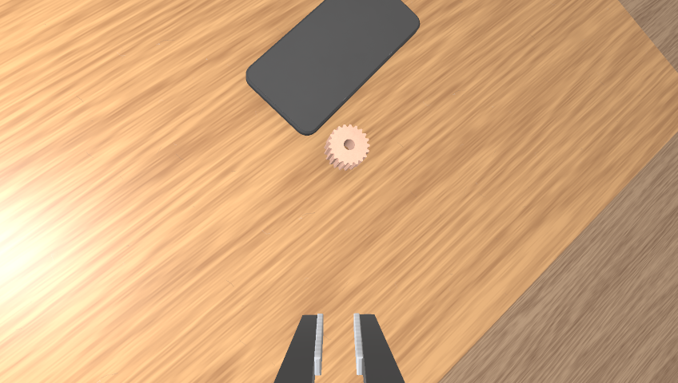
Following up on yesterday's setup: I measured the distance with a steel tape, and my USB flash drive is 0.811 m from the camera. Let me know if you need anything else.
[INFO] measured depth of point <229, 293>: 0.324 m
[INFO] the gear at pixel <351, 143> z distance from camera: 0.348 m
